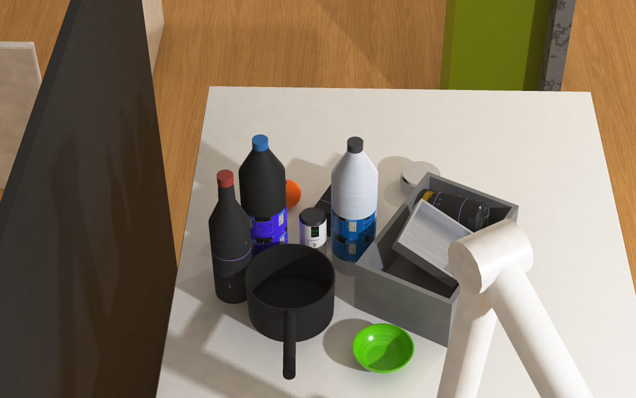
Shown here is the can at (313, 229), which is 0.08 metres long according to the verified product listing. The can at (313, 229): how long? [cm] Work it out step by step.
True span = 8.0 cm (from the question)
Answer: 8.0 cm
